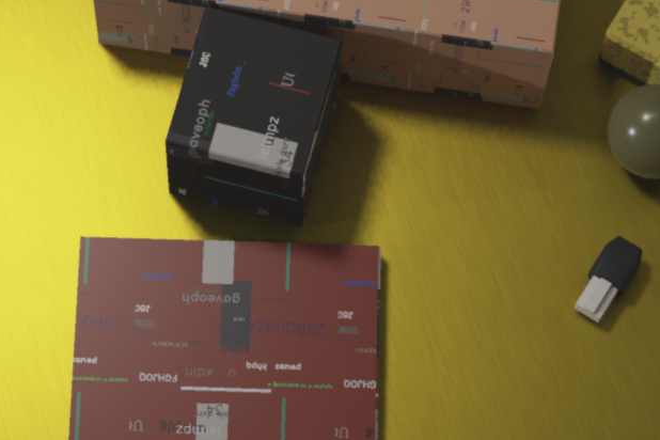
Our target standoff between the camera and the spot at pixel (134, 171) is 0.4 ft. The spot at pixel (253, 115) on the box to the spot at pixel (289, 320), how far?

In the real scene, the spot at pixel (253, 115) on the box and the spot at pixel (289, 320) are separated by 0.3 ft, point to point.

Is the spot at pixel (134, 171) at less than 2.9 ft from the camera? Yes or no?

no

